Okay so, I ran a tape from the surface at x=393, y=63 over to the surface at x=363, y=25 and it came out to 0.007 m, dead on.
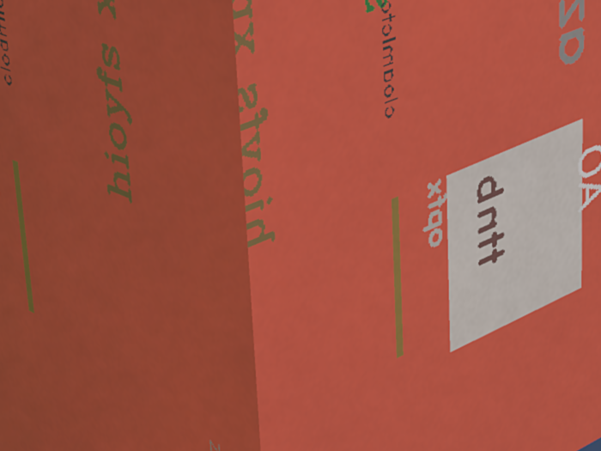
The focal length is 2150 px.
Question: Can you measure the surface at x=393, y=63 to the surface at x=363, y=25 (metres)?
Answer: 0.007 meters

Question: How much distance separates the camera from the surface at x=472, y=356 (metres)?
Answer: 0.26 meters

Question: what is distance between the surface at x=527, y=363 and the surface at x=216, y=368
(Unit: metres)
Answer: 0.047 meters

